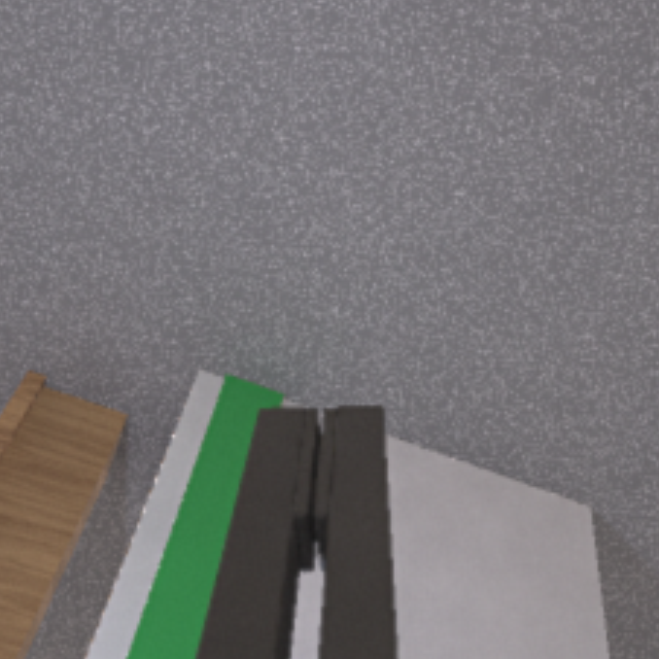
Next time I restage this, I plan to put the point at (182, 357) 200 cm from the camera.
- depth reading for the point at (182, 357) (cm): 153.4
